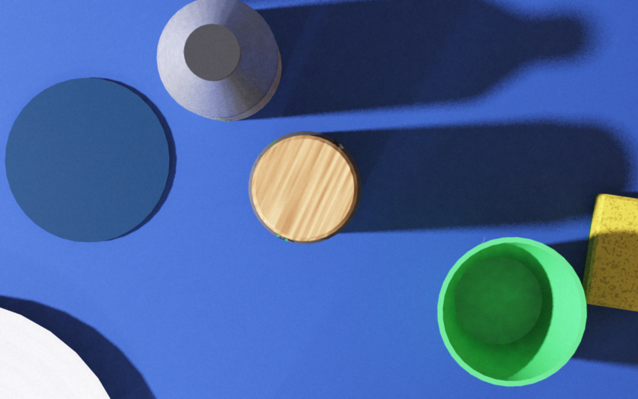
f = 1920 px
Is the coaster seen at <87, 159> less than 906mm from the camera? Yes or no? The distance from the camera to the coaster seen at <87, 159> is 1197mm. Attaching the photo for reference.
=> No
